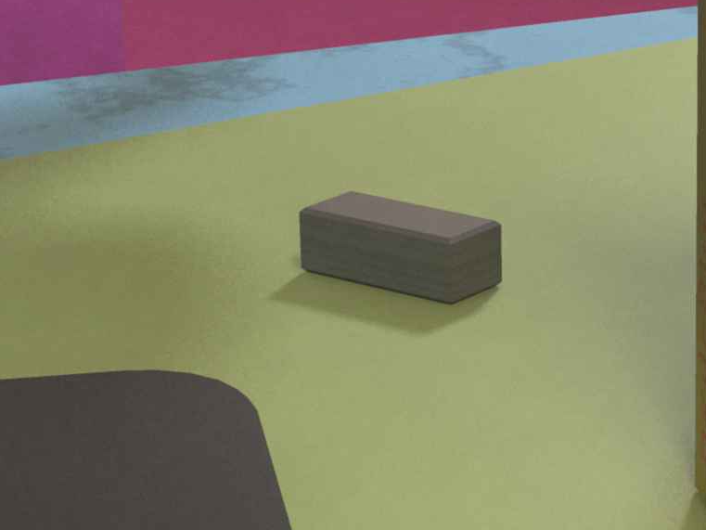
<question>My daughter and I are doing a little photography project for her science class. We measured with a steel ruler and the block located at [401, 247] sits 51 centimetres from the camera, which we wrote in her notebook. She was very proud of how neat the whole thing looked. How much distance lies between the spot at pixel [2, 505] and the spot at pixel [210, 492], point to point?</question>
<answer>2.9 centimetres</answer>
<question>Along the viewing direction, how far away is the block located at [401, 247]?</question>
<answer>51 centimetres</answer>
